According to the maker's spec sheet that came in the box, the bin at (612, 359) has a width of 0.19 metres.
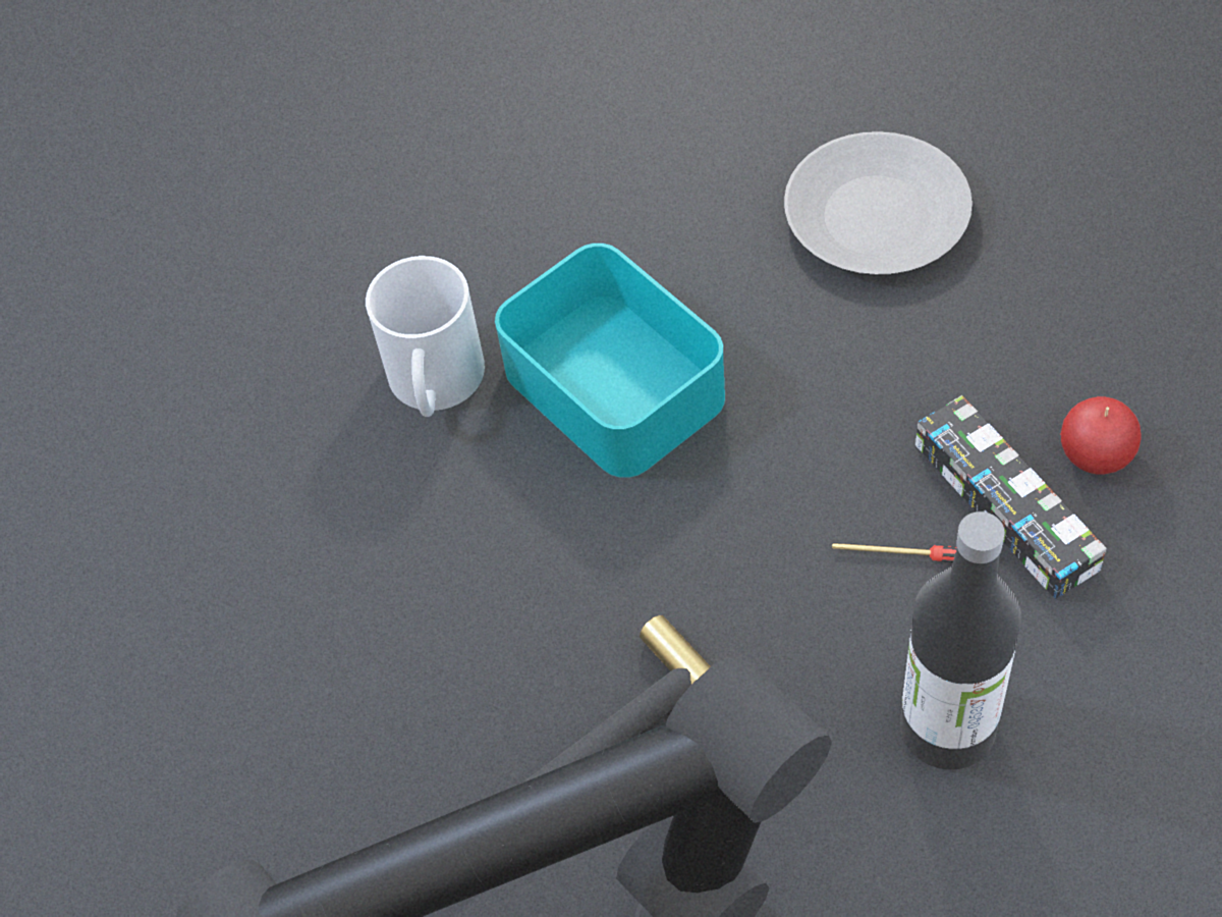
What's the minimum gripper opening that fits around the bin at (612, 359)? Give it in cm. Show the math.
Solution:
Actual size ≈ 19.0 cm (as stated)
Answer: 19.0 cm
